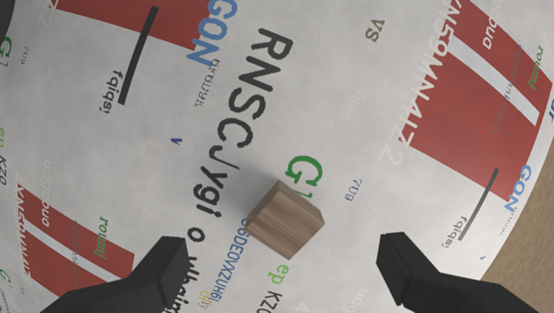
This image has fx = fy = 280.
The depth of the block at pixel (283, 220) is 14.4 cm.
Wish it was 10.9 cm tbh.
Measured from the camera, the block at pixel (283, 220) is 14.4 cm away.
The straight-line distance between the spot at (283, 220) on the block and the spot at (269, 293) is 7.2 cm.
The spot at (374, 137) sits 15.2 cm from the camera.
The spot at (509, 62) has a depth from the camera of 14 cm.
